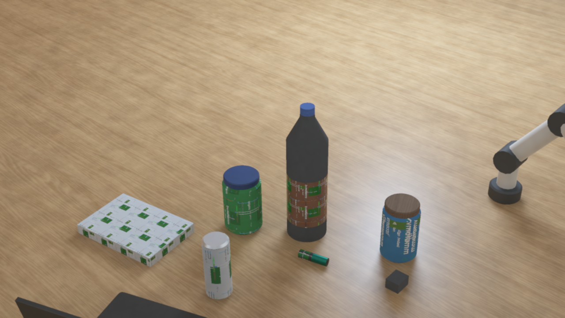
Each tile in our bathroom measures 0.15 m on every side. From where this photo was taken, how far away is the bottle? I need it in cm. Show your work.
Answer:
Physical size: about 8.6 cm
Edges: (286, 172), (327, 172)
Size in the image = 327 - 286 = 41 px
Focal length: about 740 px
Depth = focal length * physical size / size in the image = 740 * 8.6 / 41 = 155.2 cm
